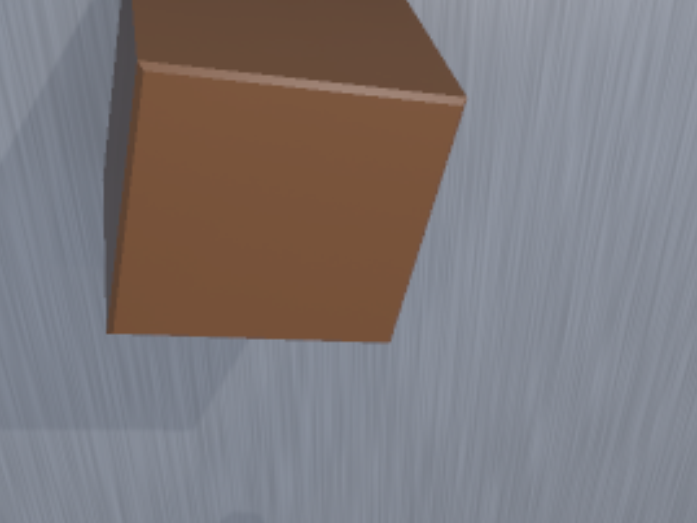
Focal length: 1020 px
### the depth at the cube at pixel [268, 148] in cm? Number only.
11.8

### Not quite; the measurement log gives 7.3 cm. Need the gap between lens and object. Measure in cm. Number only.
7.3

